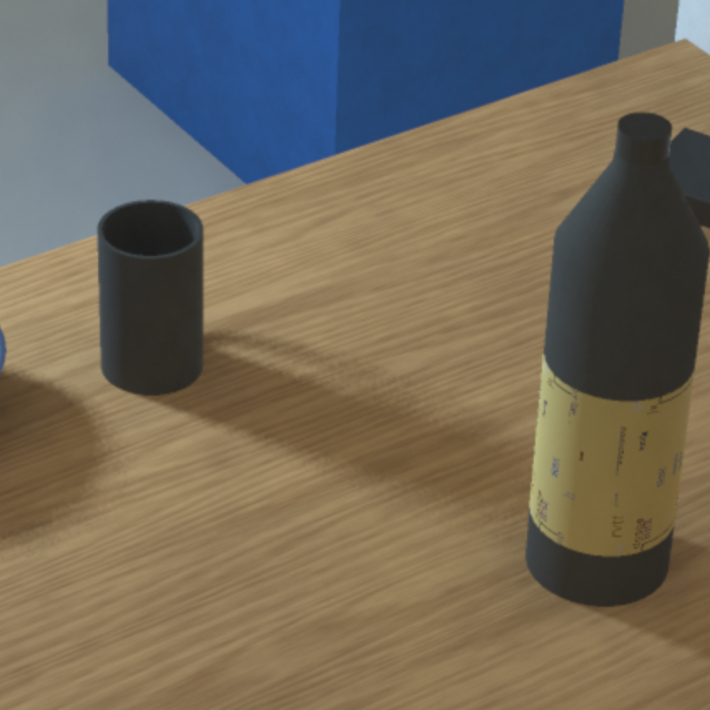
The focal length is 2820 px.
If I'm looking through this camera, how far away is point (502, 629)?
1.68 meters
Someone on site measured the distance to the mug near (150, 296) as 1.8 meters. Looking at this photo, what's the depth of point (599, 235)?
1.56 meters
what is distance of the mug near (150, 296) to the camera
1.8 meters
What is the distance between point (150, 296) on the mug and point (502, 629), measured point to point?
0.32 meters
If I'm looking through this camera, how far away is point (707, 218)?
2.02 meters
